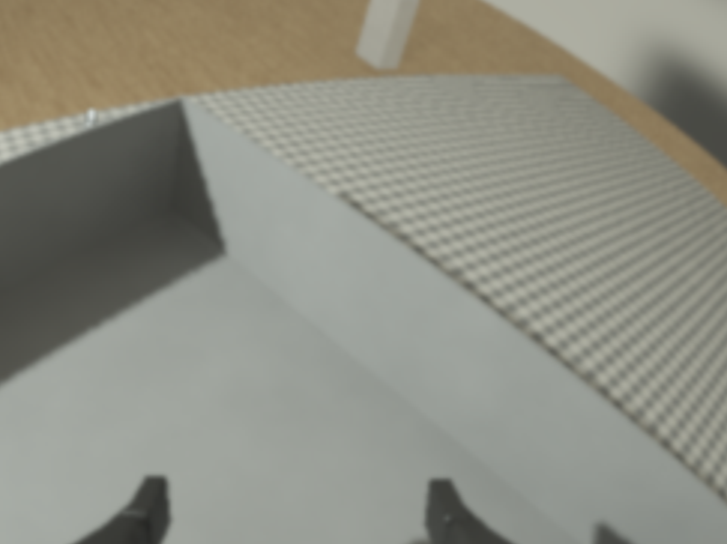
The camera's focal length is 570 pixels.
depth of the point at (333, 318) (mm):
263
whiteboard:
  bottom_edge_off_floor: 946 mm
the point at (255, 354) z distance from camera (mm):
251
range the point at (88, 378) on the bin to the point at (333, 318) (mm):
113
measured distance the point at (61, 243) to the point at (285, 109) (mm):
228
